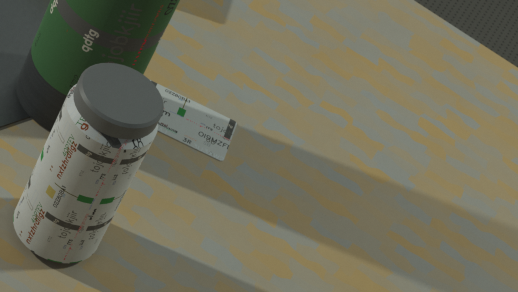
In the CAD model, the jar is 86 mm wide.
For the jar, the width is 86 mm.
